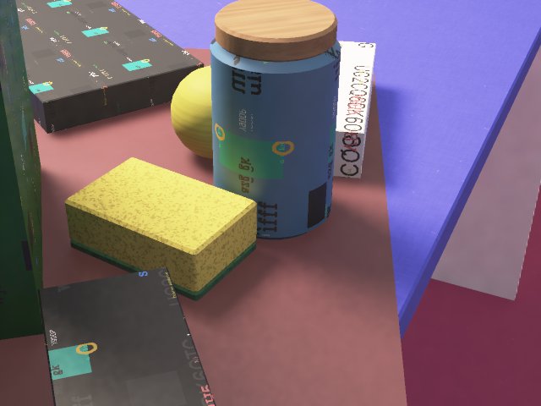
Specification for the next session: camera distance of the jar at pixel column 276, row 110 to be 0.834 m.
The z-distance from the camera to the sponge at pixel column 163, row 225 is 0.524 m.
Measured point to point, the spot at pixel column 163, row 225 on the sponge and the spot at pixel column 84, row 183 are 0.135 m apart.
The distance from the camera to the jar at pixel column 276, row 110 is 0.518 m.
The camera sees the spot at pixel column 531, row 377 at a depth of 1.383 m.
